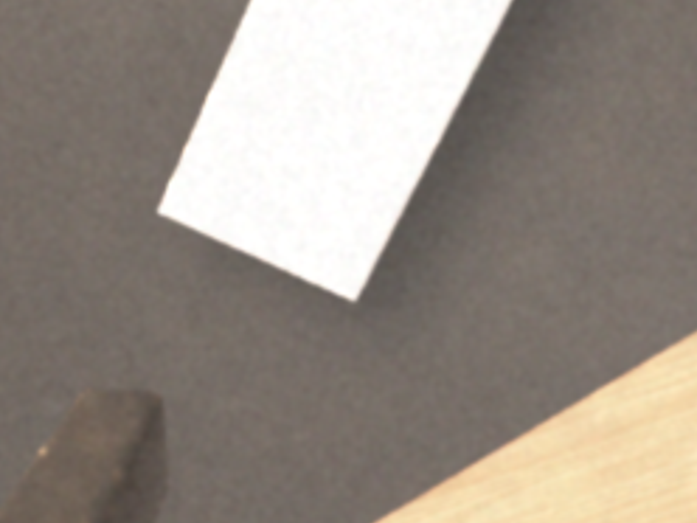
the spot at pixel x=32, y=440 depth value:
30.5 cm.
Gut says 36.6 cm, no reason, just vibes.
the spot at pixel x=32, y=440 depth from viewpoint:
30.5 cm.
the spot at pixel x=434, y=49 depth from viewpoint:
22.7 cm.
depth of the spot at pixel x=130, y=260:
28.3 cm.
